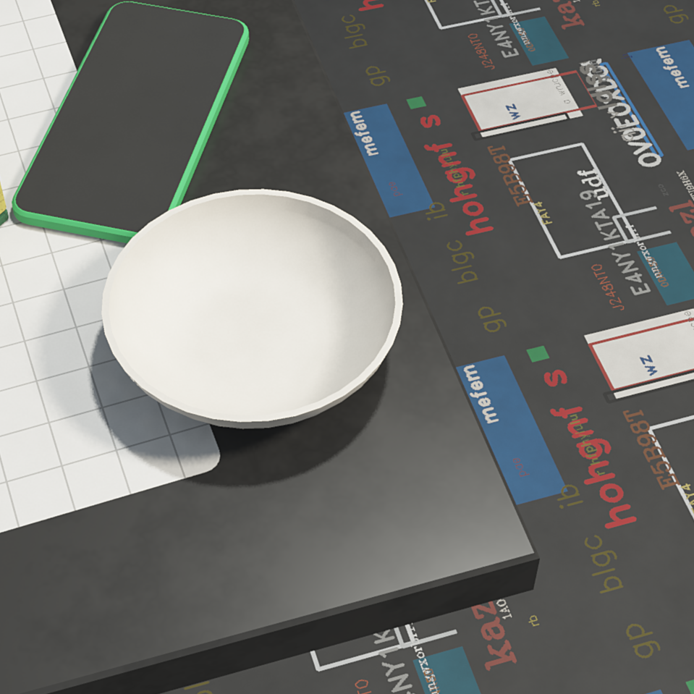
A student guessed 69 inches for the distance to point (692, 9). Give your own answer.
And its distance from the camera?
around 77 inches
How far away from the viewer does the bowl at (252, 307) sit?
around 27 inches
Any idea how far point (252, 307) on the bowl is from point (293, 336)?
around 1 inch
